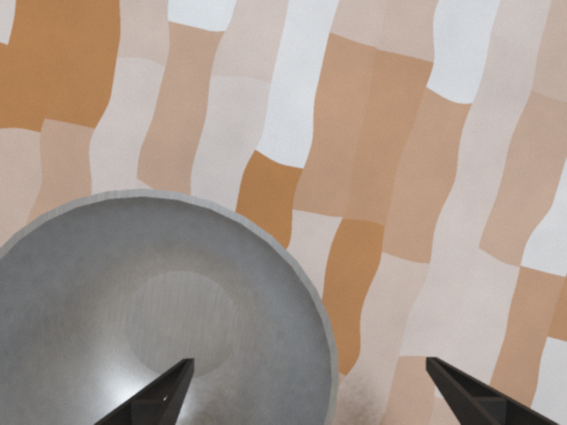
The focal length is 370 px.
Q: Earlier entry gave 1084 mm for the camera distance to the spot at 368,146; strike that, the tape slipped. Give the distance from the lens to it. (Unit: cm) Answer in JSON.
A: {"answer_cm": 19.3}
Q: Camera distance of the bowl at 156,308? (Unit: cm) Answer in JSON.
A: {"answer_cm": 19.7}
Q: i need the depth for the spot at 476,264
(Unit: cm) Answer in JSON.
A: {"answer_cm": 20.1}
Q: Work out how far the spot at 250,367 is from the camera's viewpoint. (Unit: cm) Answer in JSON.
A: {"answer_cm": 19.8}
